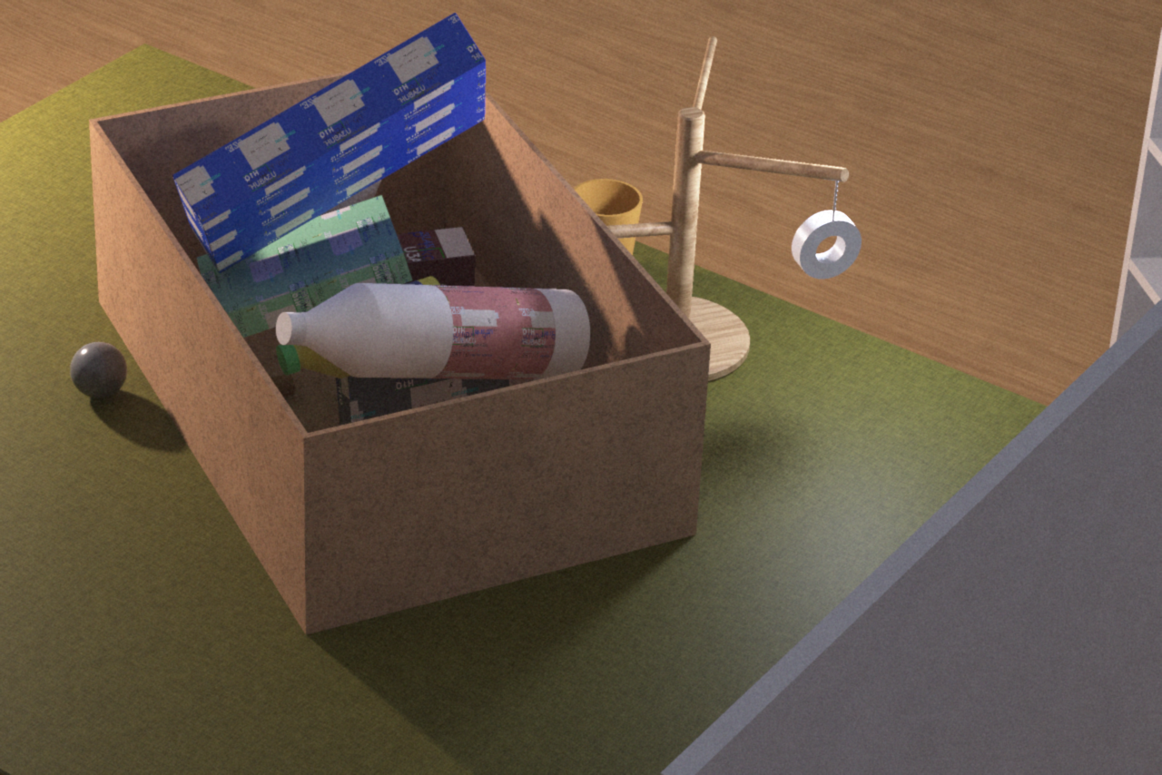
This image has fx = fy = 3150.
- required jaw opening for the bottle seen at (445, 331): 0.09 m
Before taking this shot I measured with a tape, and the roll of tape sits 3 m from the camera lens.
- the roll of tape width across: 0.06 m
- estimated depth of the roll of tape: 3 m
